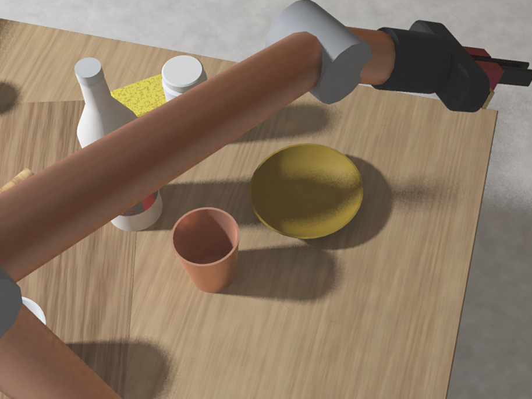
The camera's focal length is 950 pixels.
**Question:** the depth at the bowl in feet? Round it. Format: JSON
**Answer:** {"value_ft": 4}

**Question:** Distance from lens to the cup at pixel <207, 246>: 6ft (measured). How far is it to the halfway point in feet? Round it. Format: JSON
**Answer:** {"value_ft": 3}

